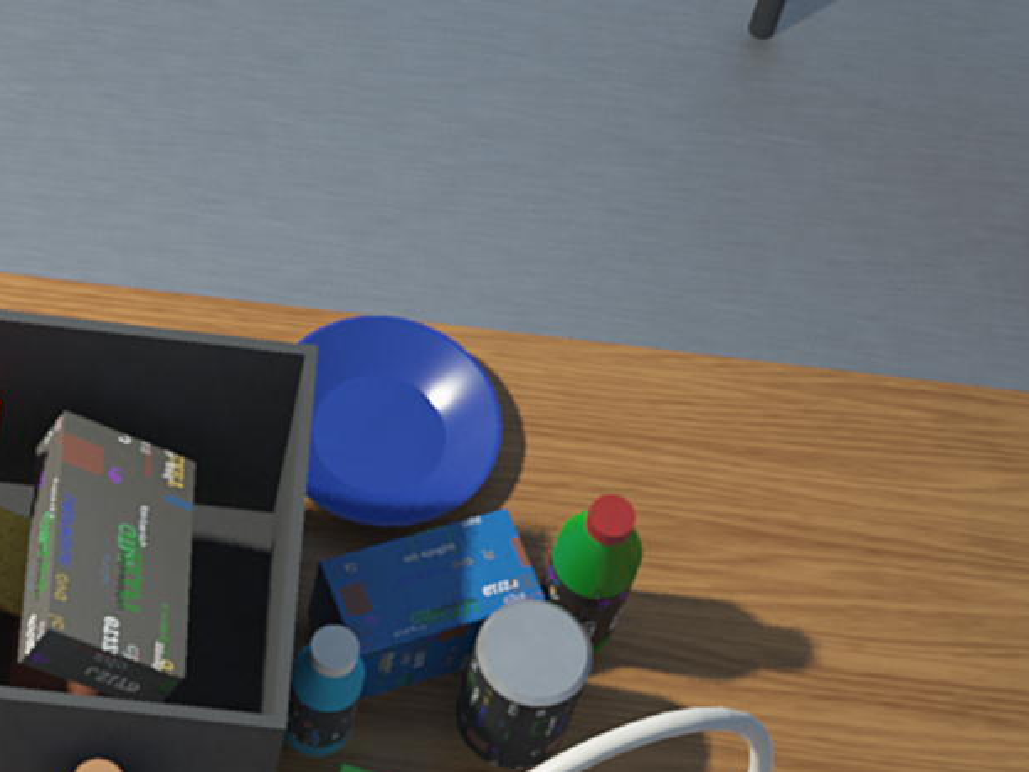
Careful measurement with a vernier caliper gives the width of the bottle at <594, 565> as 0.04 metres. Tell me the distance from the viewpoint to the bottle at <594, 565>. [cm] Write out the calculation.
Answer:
Actual span = 4.0 cm (your figure)
Endpoints: (552, 553), (632, 585)
Span in the image = sqrt((632 - 552)^2 + (585 - 553)^2) = 86 px
Focal length: about 3580 px
Distance = focal length * actual span / span in the image = 3580 * 4.0 / 86 = 166.5 cm
